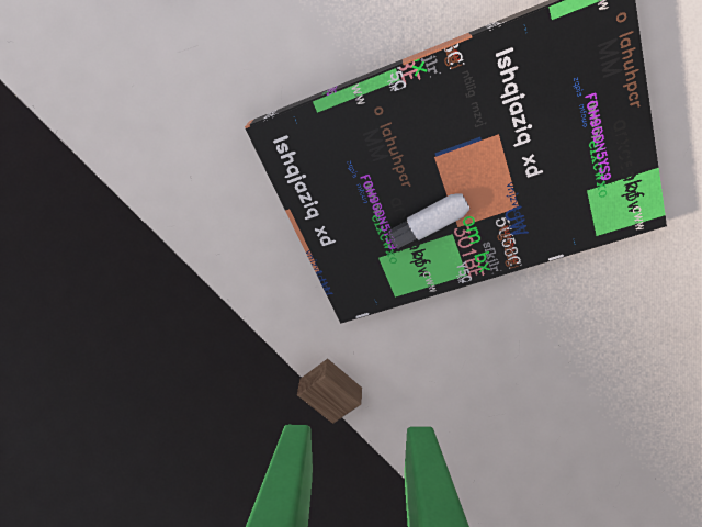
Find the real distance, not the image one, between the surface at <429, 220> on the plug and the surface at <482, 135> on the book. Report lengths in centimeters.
about 5.9 centimetres

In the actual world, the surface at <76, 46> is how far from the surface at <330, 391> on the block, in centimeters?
about 28.7 centimetres

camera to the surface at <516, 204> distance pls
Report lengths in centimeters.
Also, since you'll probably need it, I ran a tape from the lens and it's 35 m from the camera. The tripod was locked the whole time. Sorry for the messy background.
That 35 m doesn't fit this picture. I'd estimate 34.7 centimetres.

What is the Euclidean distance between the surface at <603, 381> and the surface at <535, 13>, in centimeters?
about 28.2 centimetres

